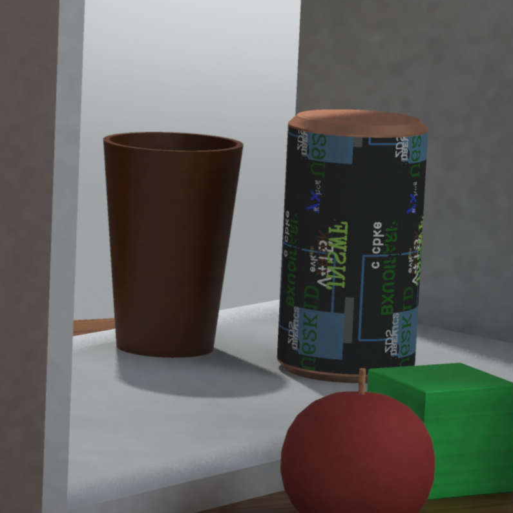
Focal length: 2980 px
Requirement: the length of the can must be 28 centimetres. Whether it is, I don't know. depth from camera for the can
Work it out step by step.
True span ≈ 13.0 cm
Opposite edges: (345, 382), (358, 110)
Span in pixels = √((358 - 345)² + (382 - 110)²) = 272 px
Depth = focal length · true span / span in pixels = 2980 · 13.0 / 272 = 142.4 cm
